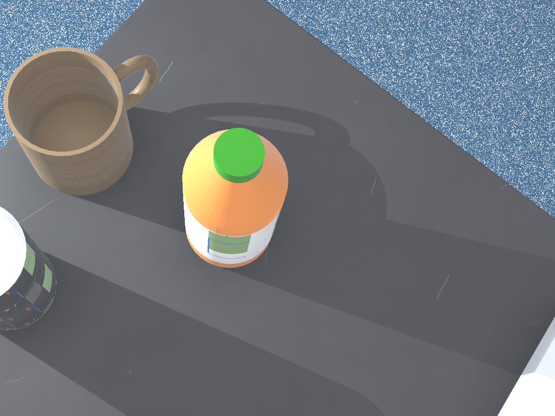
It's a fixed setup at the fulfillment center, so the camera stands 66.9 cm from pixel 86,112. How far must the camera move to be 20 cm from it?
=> 46.9 cm.
